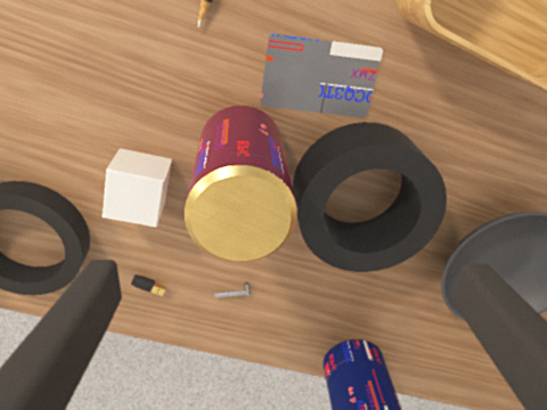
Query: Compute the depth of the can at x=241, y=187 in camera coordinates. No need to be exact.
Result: 10in
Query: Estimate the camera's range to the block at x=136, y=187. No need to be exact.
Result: 13in
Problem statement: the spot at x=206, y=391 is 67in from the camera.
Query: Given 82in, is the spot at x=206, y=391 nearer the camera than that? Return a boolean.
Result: true
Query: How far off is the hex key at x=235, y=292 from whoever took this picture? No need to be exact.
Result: 17in
